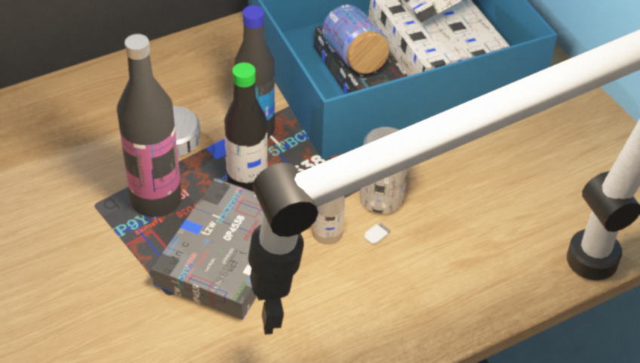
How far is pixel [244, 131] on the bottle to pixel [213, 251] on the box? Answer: Around 0.6ft, point to point.
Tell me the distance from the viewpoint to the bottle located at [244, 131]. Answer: Looks like 5.1ft.
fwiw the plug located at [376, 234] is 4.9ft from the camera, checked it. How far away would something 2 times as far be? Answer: It works out to 9.8ft.
